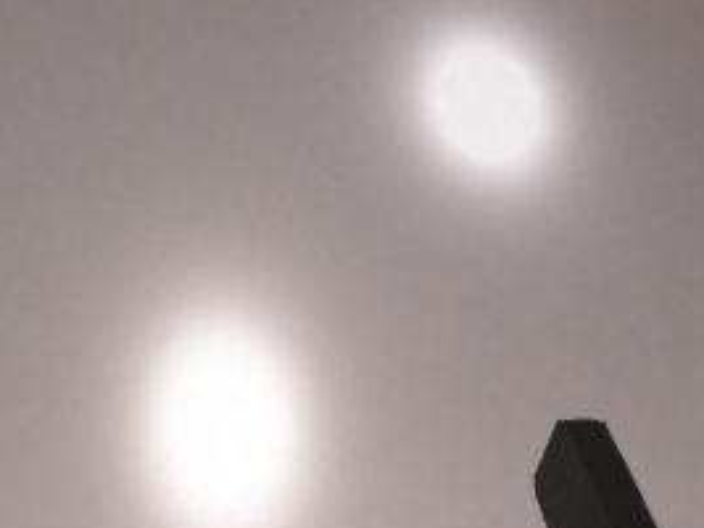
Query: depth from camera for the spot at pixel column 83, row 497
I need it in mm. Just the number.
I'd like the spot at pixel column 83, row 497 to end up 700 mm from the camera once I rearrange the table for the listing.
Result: 280
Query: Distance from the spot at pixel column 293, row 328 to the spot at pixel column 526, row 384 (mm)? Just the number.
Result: 76
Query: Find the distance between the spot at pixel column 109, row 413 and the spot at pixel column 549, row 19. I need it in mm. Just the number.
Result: 159
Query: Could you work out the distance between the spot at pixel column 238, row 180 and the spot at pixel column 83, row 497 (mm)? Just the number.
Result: 124
